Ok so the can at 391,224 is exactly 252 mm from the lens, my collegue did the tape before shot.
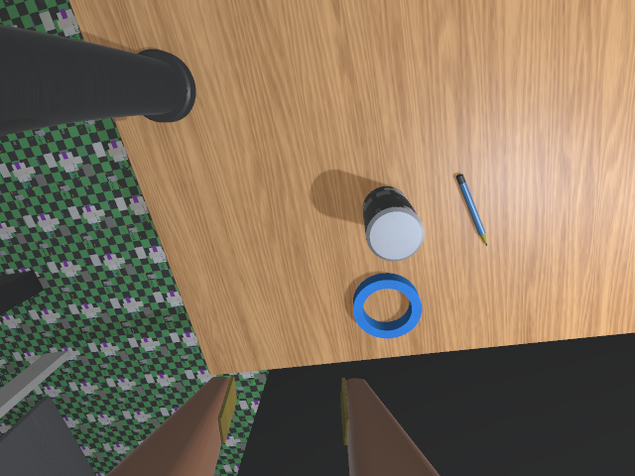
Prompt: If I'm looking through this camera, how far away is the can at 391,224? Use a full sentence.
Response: The camera is separated from the can at 391,224 by 252 mm.

